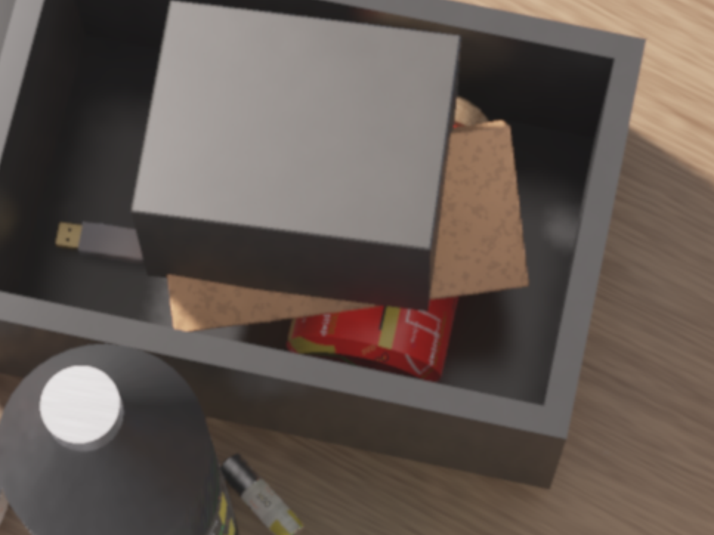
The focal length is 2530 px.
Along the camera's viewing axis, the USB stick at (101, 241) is 130 cm out.
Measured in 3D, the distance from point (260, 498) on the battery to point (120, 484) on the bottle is 26 cm.
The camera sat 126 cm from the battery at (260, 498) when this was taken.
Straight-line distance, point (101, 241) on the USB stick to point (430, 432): 21 cm.
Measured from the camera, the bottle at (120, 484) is 100 cm away.
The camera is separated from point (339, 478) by 128 cm.
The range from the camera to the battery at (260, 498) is 126 cm.
